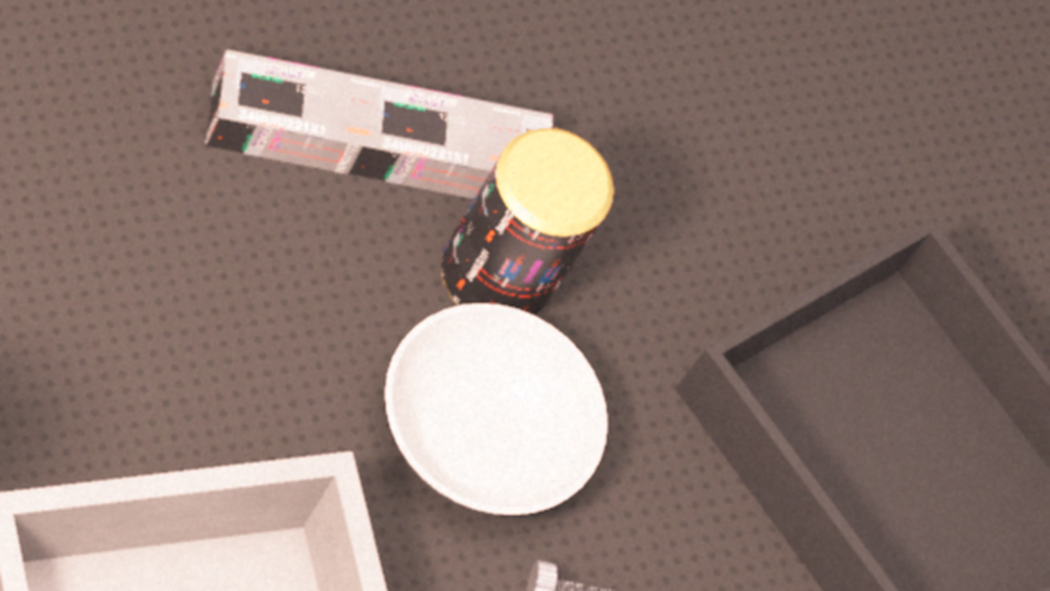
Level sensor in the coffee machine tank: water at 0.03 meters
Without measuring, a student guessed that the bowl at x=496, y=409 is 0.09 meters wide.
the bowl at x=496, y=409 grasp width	0.12 meters
